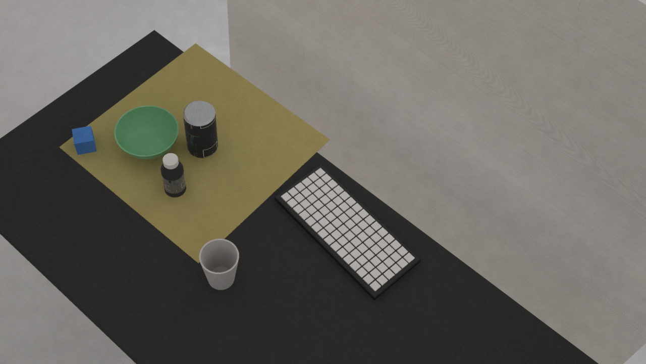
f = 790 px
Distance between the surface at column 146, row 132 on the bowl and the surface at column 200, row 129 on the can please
0.18 m
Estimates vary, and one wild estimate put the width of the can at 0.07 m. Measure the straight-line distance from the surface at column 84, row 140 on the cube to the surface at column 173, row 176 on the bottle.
0.23 m
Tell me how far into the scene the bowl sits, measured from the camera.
1.73 m
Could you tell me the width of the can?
0.06 m
